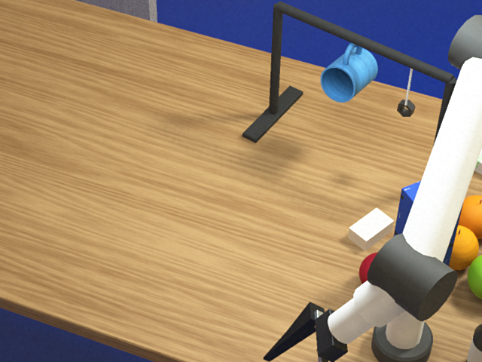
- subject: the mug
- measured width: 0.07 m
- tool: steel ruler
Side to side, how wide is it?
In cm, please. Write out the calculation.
True span = 7.0 cm (as stated)
So the width is 7.0 cm.
